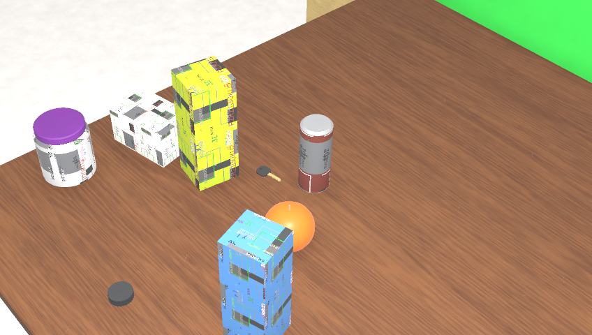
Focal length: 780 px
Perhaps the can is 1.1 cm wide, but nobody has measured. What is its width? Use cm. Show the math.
Depth ≈ 125.9 cm
Endpoints: (299, 152), (331, 154)
Size in pixels = √((331 − 299)² + (154 − 152)²) = 32 px
Actual size = depth × size in pixels / focal length = 125.9 × 32 / 780 = 5.2 cm
